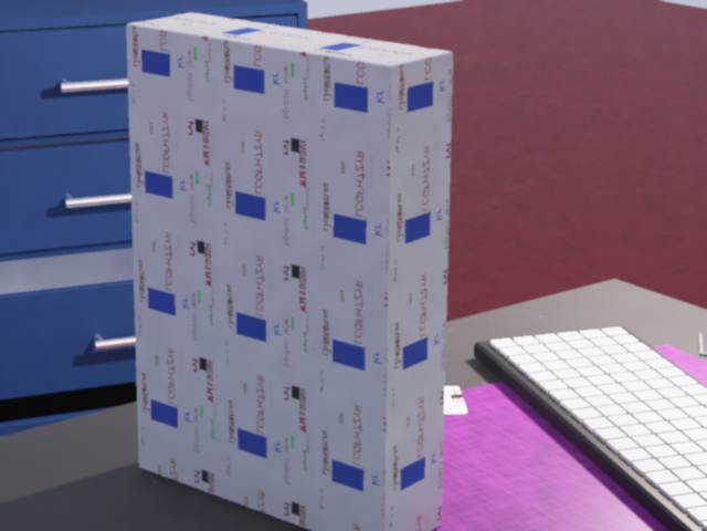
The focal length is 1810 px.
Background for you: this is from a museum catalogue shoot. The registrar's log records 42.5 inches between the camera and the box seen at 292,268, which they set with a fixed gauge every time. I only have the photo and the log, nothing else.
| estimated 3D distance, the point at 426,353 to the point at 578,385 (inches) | 10.7 |
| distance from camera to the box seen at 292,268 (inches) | 42.5 |
